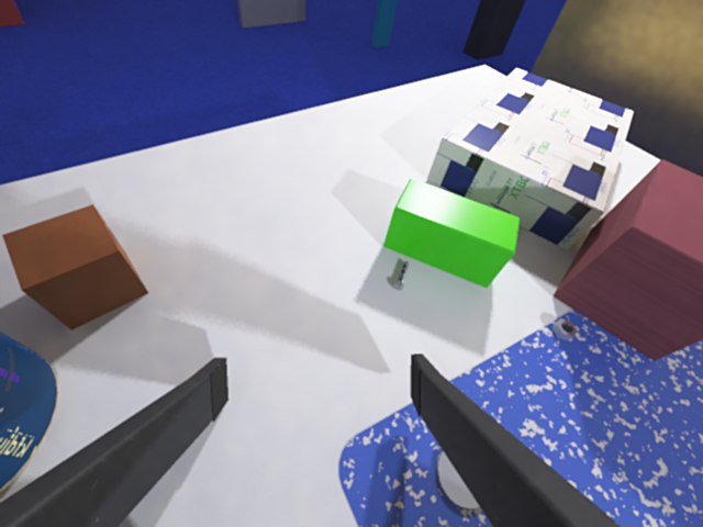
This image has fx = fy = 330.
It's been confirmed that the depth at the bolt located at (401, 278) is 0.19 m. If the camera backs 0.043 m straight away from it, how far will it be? 0.233 m
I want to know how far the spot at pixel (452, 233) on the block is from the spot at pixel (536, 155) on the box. approx. 0.107 m
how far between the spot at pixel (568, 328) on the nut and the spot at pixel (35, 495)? approx. 0.219 m
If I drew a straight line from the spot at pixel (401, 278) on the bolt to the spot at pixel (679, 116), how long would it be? approx. 0.472 m
